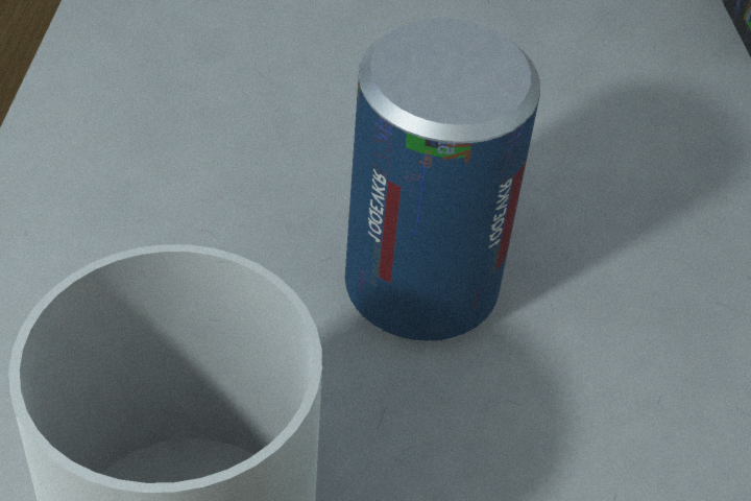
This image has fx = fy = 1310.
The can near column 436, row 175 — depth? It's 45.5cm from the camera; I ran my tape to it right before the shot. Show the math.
Depth = 45.5 cm (your figure)
So the depth is 45.5 cm.
